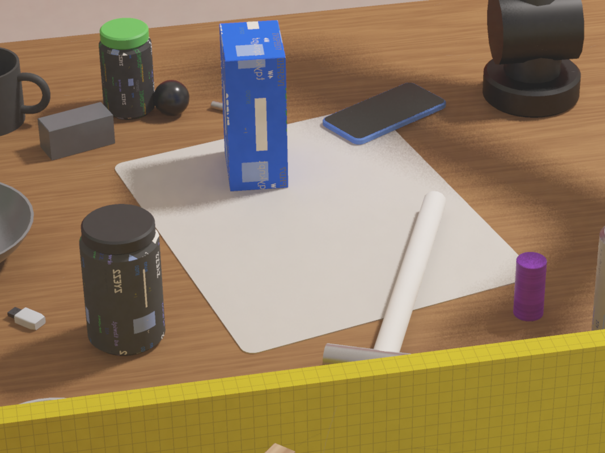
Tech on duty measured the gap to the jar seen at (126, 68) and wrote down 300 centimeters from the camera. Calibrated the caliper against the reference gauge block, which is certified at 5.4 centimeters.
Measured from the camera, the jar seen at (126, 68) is 300 centimeters away.
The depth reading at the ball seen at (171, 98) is 303 centimeters.
